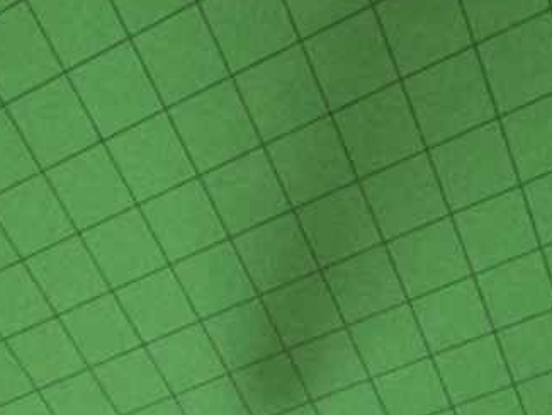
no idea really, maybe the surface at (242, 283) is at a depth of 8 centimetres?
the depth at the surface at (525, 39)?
12.5 centimetres

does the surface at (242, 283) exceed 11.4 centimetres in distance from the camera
yes

